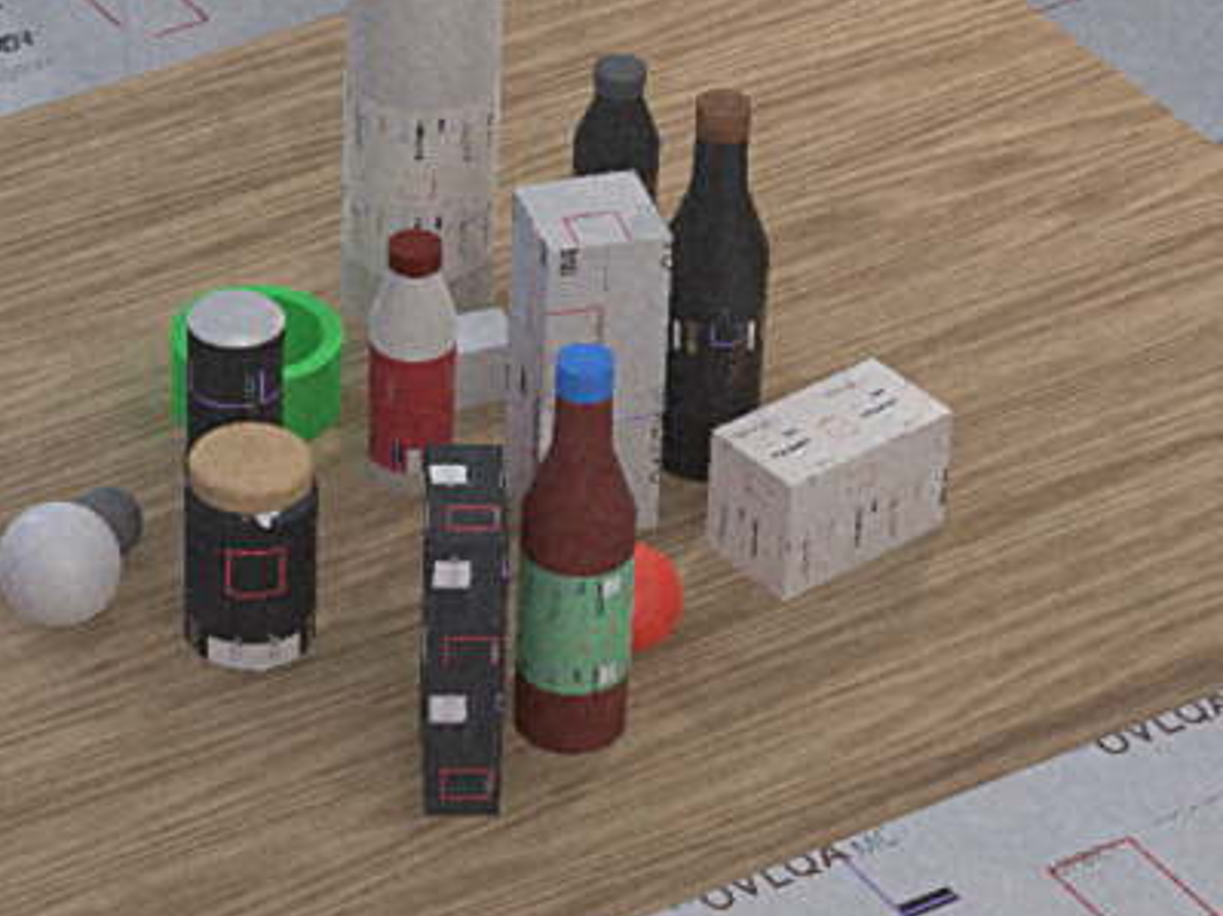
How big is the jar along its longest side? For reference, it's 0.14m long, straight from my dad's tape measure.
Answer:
0.14m
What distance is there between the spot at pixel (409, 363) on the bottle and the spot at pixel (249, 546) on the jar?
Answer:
about 0.2m
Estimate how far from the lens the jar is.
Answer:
about 3.48m
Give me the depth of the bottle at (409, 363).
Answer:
about 3.63m
